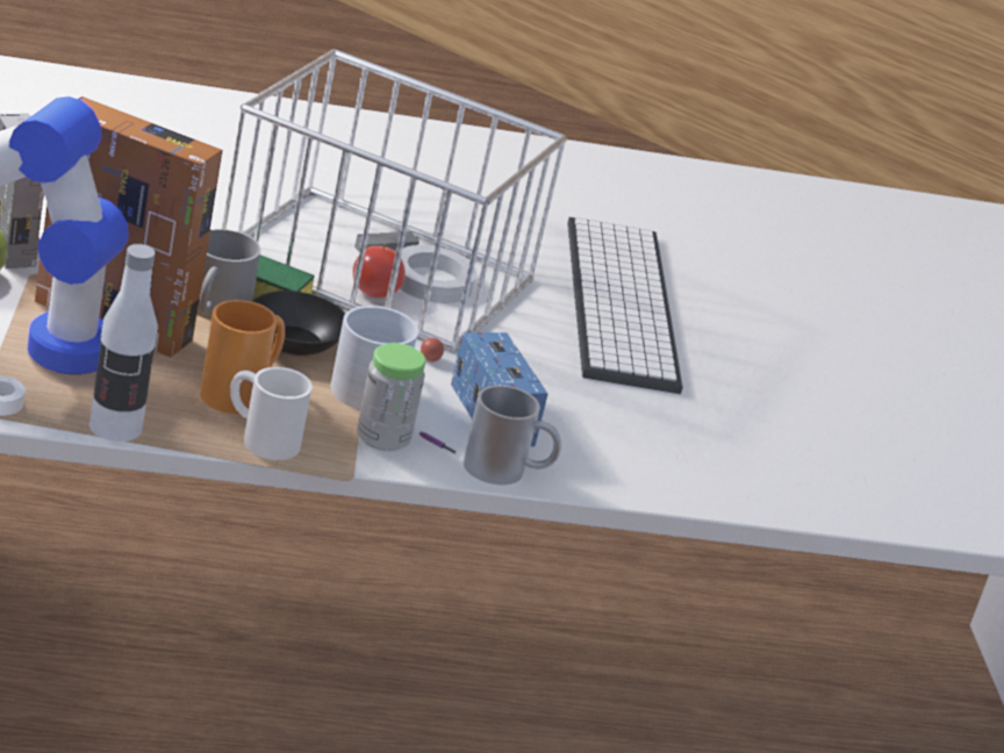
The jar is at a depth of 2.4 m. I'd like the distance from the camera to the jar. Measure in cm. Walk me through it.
Distance = 240.0 cm (as stated)
So the depth is 240.0 cm.
